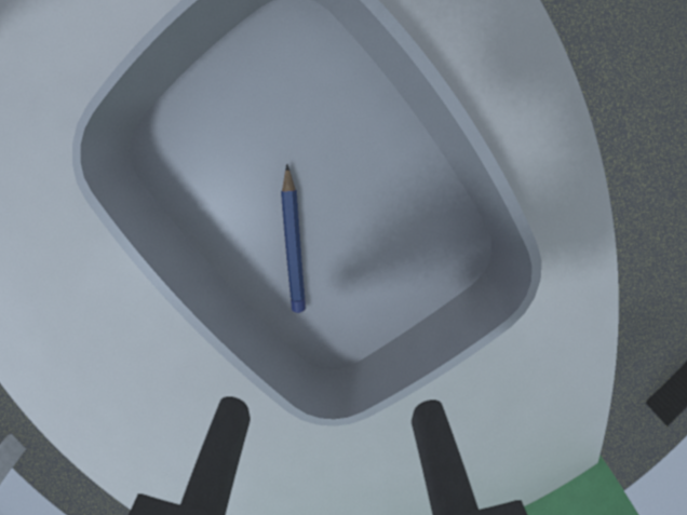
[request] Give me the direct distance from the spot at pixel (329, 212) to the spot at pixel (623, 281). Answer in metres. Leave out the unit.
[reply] 1.39
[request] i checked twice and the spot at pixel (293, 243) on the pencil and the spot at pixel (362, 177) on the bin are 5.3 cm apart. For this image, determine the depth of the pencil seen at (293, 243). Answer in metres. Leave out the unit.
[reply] 0.175
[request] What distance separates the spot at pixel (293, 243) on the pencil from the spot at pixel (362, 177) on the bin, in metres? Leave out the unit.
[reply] 0.053
